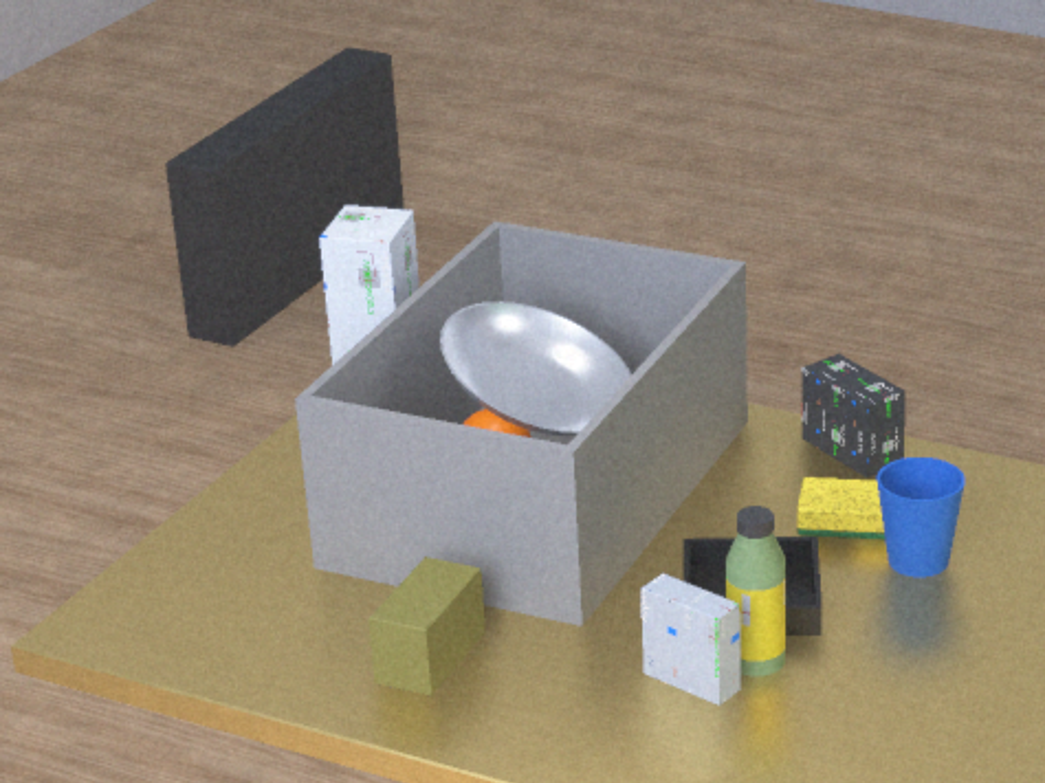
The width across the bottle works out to 0.05 m.
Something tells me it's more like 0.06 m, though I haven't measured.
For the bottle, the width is 0.05 m.
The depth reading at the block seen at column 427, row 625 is 2.15 m.
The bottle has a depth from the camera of 2.15 m.
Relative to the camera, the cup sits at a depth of 2.28 m.
